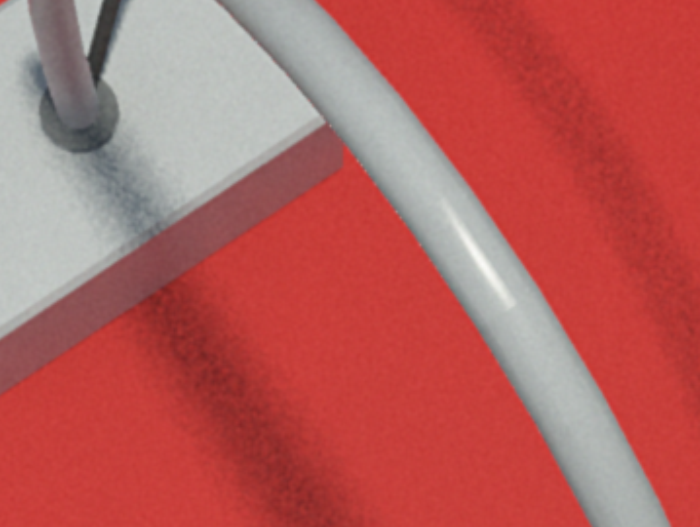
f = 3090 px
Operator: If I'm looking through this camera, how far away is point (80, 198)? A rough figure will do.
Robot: 0.72 m.
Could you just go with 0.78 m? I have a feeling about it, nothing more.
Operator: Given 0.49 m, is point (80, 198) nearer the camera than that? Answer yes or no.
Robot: No.
